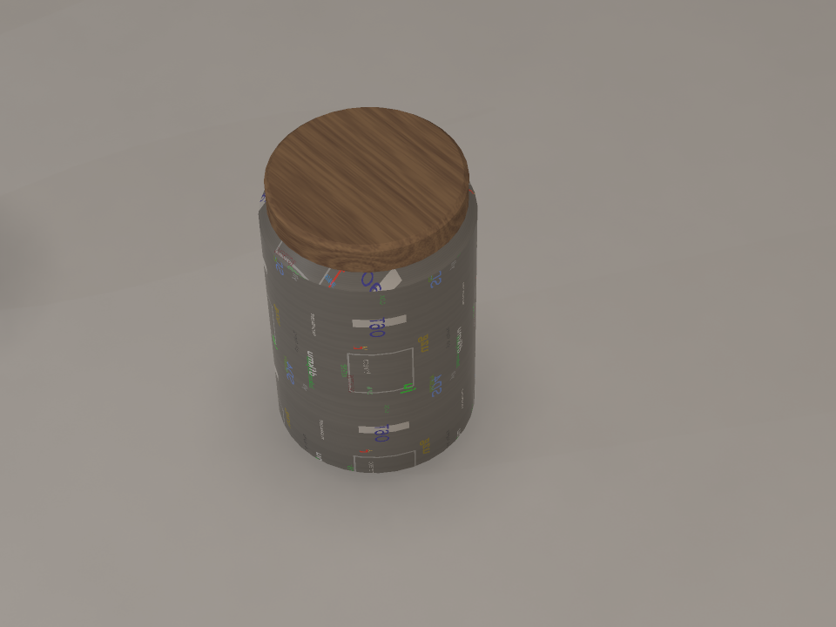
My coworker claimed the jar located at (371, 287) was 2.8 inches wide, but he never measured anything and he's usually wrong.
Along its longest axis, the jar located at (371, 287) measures 6.1 inches.
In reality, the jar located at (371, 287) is 3.3 inches wide.
